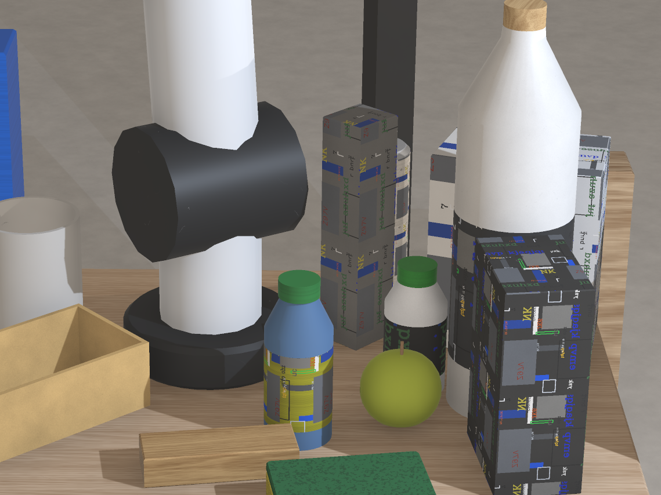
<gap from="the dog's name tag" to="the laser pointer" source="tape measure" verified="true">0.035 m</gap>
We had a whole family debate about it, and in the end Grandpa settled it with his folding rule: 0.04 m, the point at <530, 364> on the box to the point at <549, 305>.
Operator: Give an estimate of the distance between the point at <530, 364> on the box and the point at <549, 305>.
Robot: From what you told me, 0.04 m.
